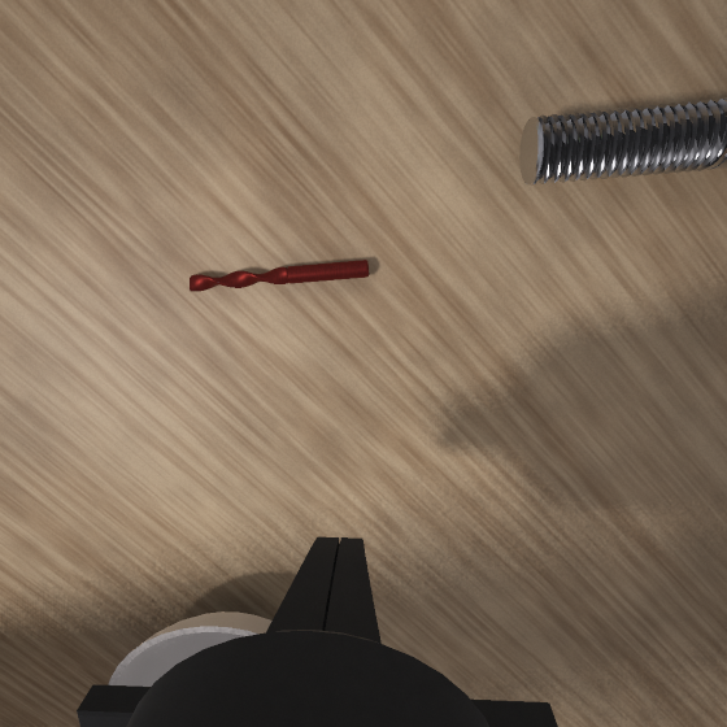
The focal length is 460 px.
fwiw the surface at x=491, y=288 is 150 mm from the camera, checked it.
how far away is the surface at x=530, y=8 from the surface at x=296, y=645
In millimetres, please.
162 mm.
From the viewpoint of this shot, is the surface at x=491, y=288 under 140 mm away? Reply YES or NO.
NO.
